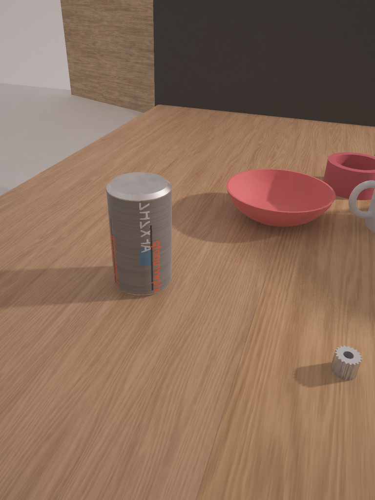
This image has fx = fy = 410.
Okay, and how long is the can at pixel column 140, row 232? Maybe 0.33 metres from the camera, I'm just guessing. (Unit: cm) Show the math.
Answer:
Depth ≈ 44.3 cm
Opposite edges: (139, 172), (139, 295)
Apparent size = 295 - 172 = 123 px
Real size = depth * apparent size / focal length = 44.3 * 123 / 410 = 13.3 cm
